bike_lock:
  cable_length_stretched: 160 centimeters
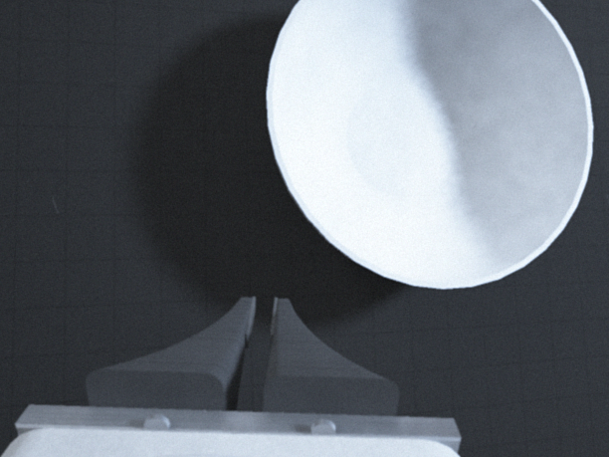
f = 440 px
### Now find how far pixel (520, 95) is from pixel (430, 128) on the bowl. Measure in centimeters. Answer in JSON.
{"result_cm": 6.2}

